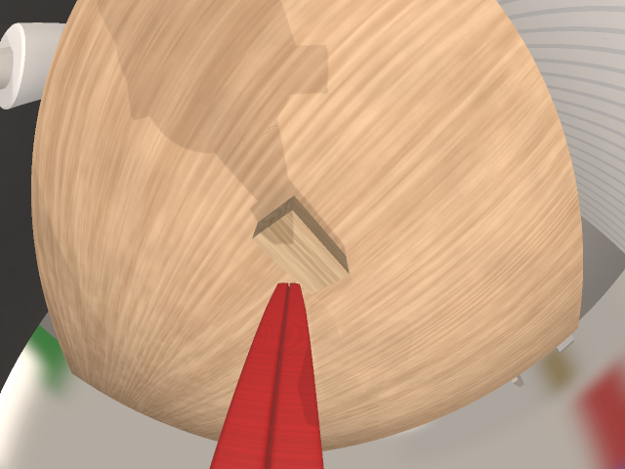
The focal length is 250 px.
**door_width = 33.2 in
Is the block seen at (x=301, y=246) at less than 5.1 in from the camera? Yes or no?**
no

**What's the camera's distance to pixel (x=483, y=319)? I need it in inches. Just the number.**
10.2

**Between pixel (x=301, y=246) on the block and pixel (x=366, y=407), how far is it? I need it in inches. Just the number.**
17.1

